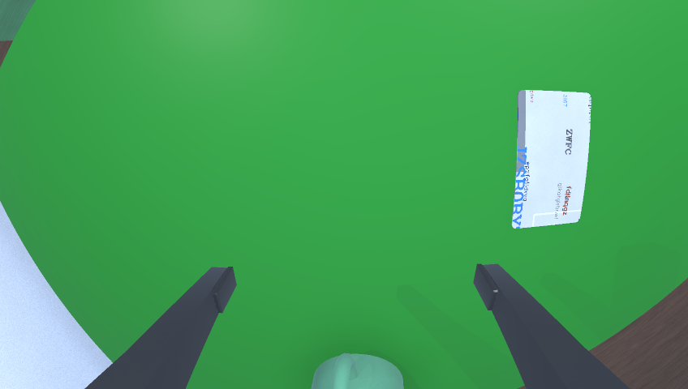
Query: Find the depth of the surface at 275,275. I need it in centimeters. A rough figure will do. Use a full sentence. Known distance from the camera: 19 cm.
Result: The camera sees the surface at 275,275 at a depth of 19 cm.
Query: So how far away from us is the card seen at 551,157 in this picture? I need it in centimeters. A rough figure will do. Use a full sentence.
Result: In camera coordinates, the card seen at 551,157 has a depth of 15 cm.
